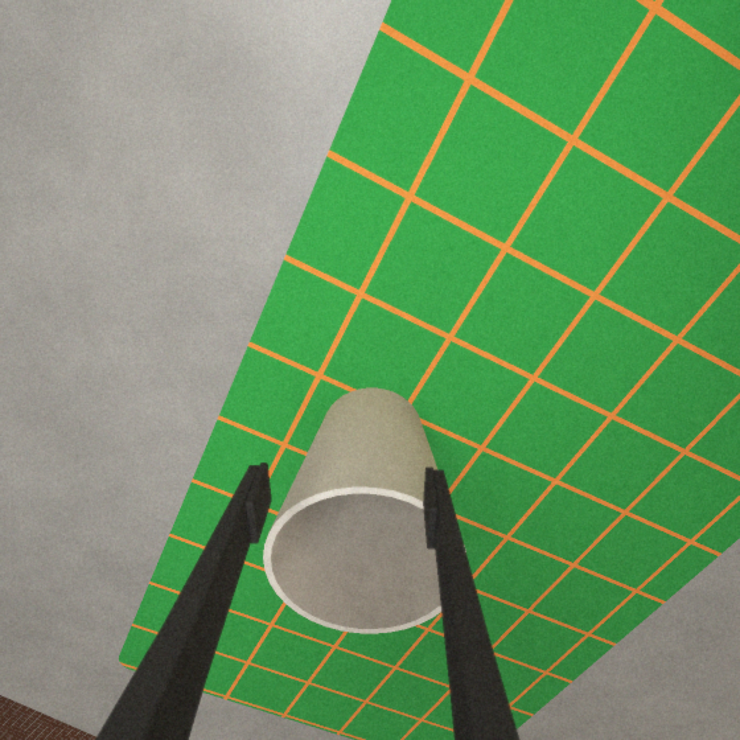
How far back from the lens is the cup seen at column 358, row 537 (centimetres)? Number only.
24.5
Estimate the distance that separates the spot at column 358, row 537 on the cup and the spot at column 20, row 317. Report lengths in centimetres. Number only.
20.9
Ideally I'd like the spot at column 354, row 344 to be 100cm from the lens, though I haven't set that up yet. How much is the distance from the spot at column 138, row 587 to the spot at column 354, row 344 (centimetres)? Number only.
24.5
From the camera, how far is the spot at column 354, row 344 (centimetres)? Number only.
25.2
